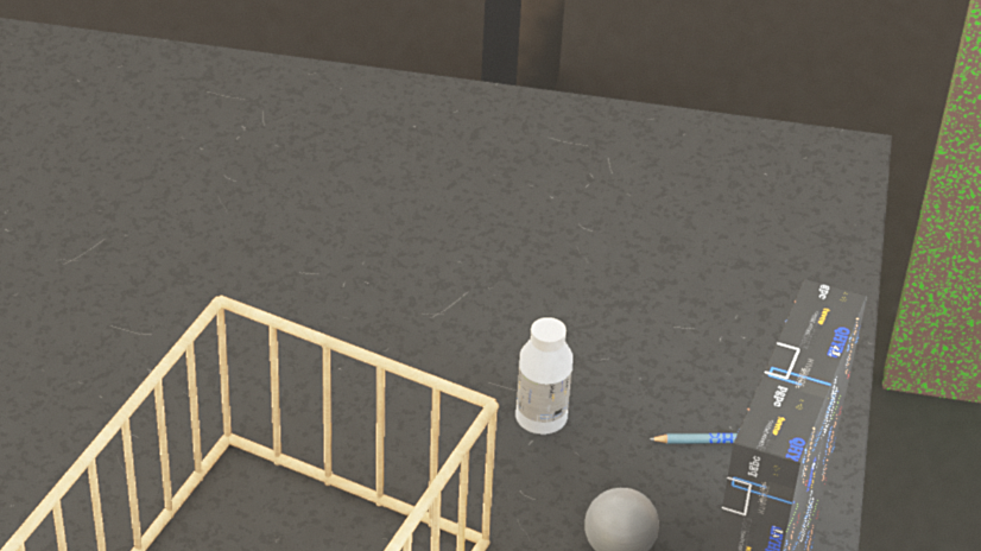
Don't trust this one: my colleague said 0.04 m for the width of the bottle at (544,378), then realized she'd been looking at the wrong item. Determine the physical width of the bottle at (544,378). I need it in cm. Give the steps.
Distance from the camera ≈ 204.8 cm
Edge pixels: (520, 374), (570, 377)
Size in pixels = √((570 − 520)² + (377 − 374)²) = 50 px
Focal length ≈ 2300 px
Physical size = distance from the camera × size in pixels ÷ focal length = 204.8 × 50 ÷ 2300 = 4.5 cm
